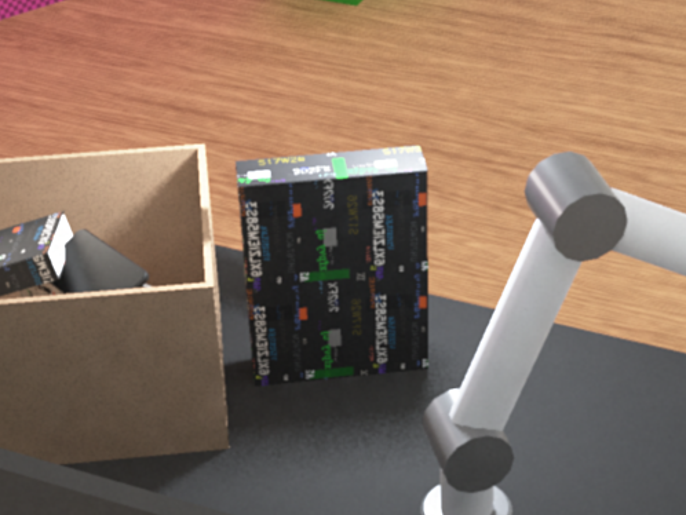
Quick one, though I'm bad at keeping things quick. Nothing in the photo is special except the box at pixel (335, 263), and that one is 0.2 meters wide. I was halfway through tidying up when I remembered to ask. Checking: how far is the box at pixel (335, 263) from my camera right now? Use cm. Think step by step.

Real span = 20.0 cm (from the question)
Endpoints: (246, 273), (427, 258)
Span in the image = sqrt((427 - 246)^2 + (273 - 258)^2) = 182 px
Focal length: about 1620 px
Distance from the camera = focal length * real span / span in the image = 1620 * 20.0 / 182 = 178.0 cm
